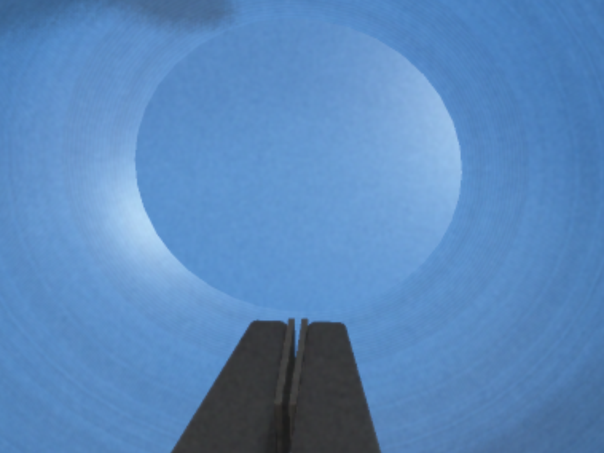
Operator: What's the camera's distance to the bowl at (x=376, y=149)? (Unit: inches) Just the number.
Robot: 7.6
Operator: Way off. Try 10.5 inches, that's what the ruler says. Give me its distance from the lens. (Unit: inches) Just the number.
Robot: 10.5
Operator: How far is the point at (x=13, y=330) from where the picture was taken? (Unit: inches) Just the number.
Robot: 10.8
